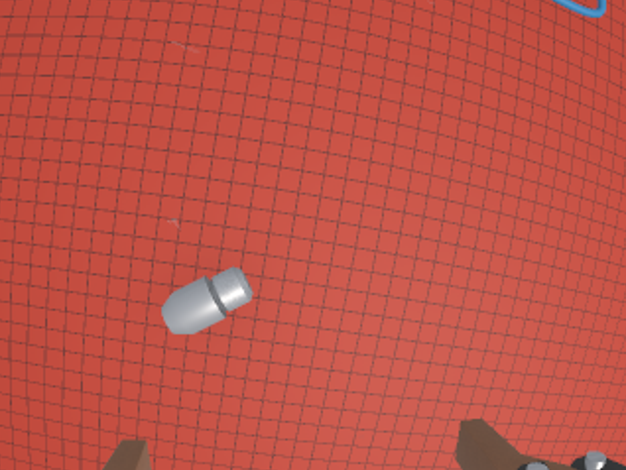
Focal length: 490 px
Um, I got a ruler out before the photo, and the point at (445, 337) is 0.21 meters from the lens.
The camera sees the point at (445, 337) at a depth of 0.21 meters.
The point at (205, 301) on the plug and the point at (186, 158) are 0.057 meters apart.
